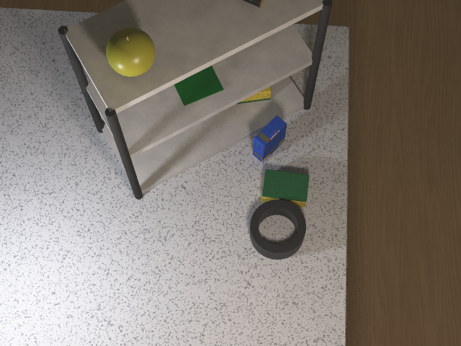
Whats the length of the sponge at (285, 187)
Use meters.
0.08
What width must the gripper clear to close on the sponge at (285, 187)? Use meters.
0.06
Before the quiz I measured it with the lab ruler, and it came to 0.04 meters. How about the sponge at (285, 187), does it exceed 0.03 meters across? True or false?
true
